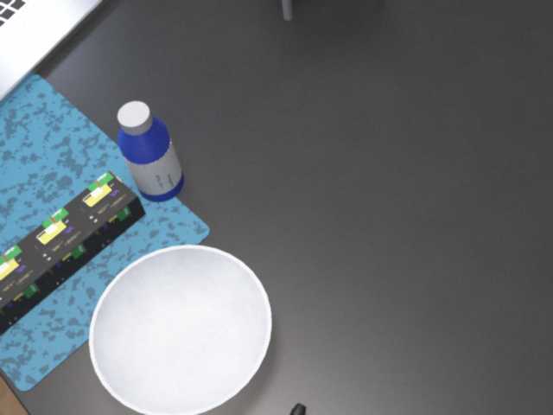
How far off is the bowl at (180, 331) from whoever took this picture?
72 cm
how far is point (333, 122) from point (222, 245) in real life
18.9 cm
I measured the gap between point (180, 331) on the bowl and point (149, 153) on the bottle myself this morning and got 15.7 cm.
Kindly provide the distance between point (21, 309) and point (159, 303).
12.3 cm
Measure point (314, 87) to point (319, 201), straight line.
13.9 cm
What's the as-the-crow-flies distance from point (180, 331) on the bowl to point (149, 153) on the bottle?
15.7 cm
